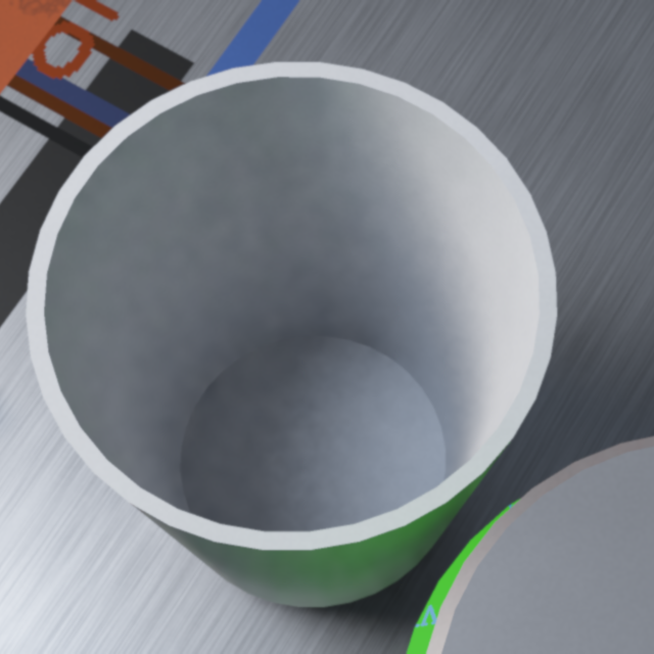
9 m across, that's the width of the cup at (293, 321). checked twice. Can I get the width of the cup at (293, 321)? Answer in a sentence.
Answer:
It looks closer to 9 centimetres, so I'd double-check that 9 m.
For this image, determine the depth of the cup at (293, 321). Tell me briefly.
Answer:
Maybe 41.1 centimetres.
